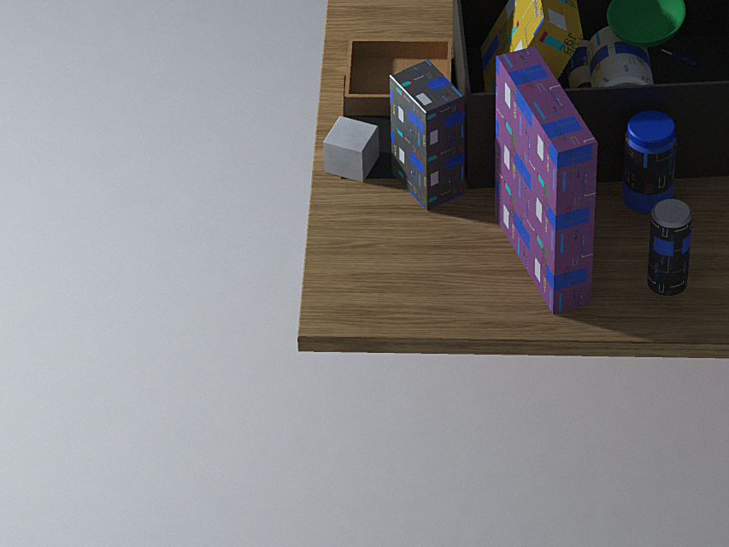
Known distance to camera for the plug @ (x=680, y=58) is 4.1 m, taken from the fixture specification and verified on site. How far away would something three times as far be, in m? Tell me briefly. It works out to 12.3 m.
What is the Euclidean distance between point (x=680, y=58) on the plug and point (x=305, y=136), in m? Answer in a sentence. Measured point to point, point (x=680, y=58) on the plug and point (x=305, y=136) are 1.13 m apart.
